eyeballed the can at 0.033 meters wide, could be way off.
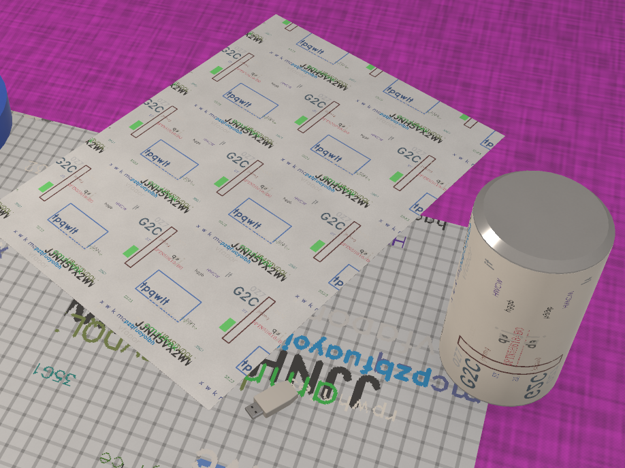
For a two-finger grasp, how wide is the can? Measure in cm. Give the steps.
Depth ≈ 49.3 cm
Opposite edges: (458, 262), (584, 314)
Span in the image = √((584 − 458)² + (314 − 262)²) = 136 px
Focal length ≈ 1000 px
True span = depth × span in the image / focal length = 49.3 × 136 / 1000 = 6.7 cm
